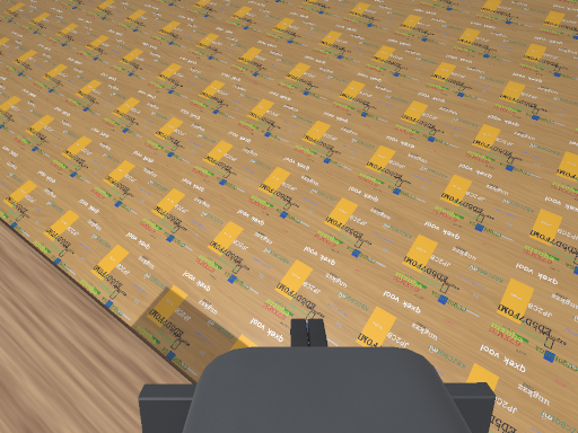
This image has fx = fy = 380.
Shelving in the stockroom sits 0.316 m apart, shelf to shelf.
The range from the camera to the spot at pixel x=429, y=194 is 1.103 m.
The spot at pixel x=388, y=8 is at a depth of 1.65 m.
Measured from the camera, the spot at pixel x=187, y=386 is 0.104 m away.
